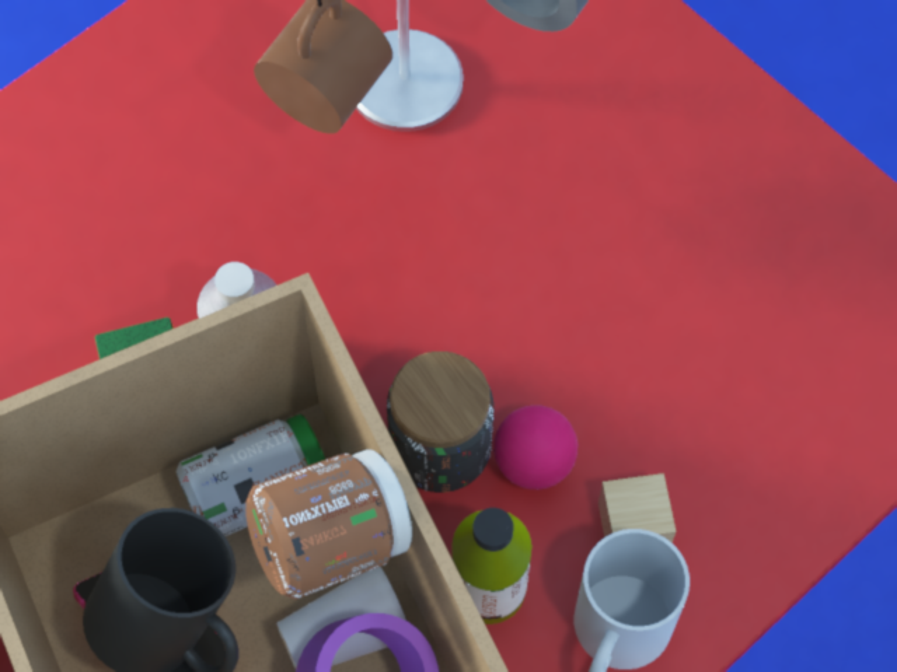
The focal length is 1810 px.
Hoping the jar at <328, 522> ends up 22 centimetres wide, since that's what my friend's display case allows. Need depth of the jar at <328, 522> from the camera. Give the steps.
Physical size ≈ 11.4 cm
Endpoints: (256, 549), (402, 493)
Size in pixels = √((402 - 256)² + (549 - 493)²) = 156 px
Distance = focal length × physical size / size in pixels = 1810 × 11.4 / 156 = 132.3 cm
